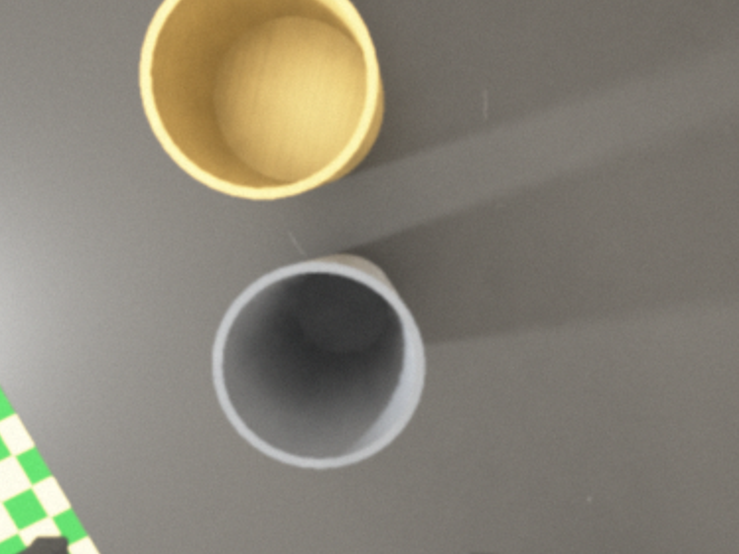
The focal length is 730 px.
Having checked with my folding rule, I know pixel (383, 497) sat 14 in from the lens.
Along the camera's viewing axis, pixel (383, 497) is 14 in out.
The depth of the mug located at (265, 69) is 13 in.
